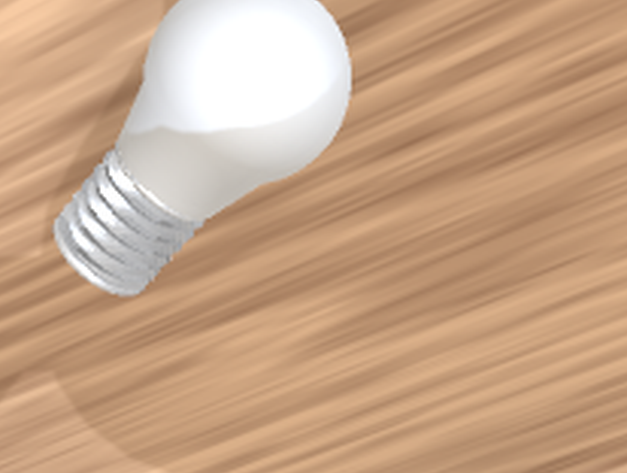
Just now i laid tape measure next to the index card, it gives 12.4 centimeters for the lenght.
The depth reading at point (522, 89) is 12.6 centimeters.
